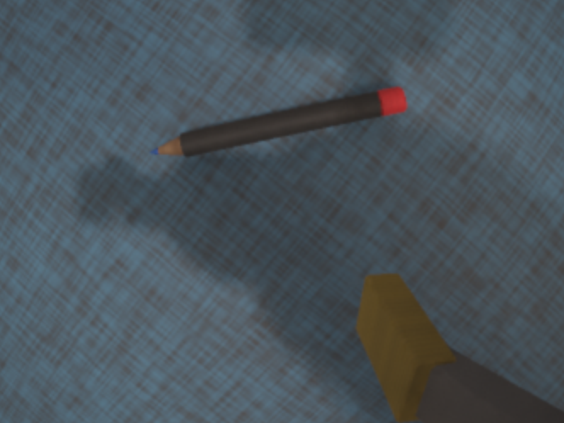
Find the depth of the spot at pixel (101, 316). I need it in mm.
The spot at pixel (101, 316) sits about 240 millimeters away.
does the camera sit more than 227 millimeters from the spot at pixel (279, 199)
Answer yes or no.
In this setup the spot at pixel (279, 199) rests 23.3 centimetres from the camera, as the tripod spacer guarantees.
Yes.
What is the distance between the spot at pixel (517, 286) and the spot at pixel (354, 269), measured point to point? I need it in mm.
Straight line: 91 millimeters.
